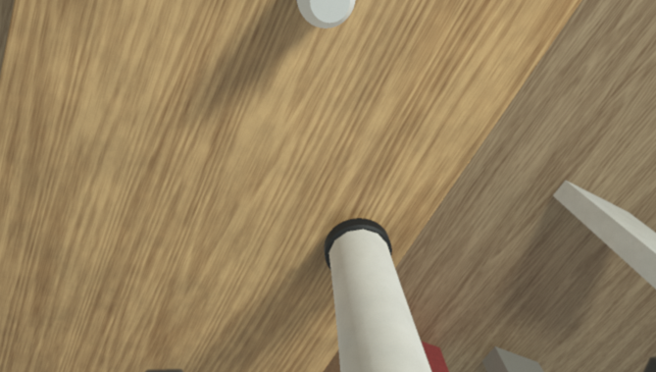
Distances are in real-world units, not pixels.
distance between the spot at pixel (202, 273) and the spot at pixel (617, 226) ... 133.8 centimetres
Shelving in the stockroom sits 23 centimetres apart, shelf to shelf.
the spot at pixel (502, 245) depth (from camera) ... 180.3 centimetres
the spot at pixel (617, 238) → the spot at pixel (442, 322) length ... 82.1 centimetres
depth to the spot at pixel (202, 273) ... 61.1 centimetres
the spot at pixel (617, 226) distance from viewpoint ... 140.9 centimetres
